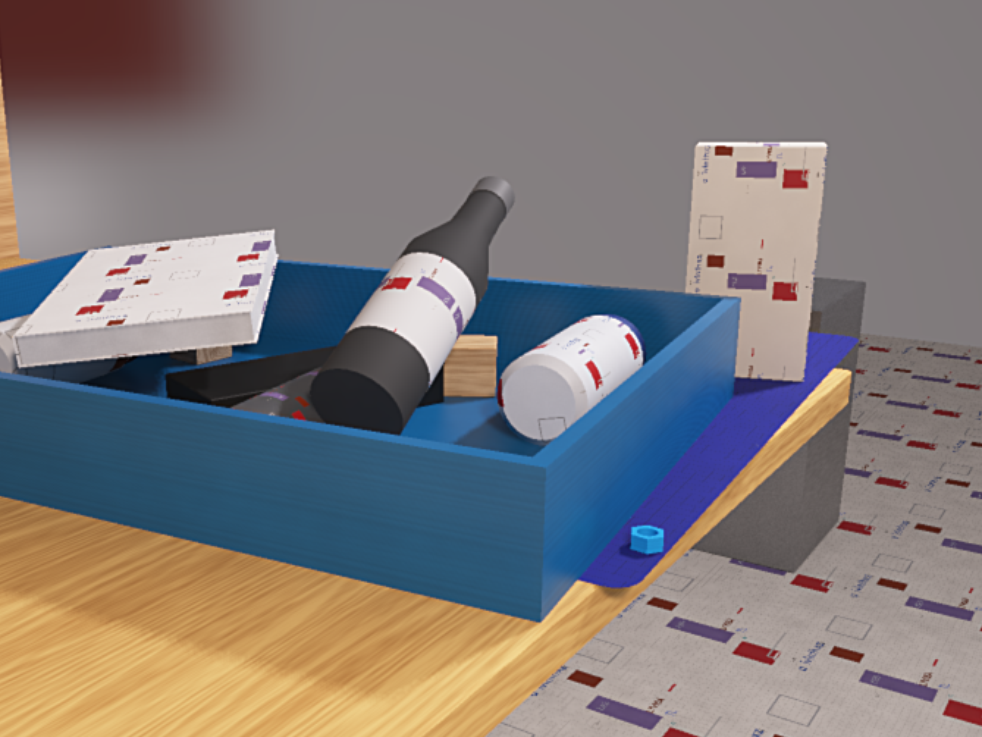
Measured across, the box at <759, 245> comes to 91mm.
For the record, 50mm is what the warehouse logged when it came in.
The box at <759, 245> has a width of 50mm.
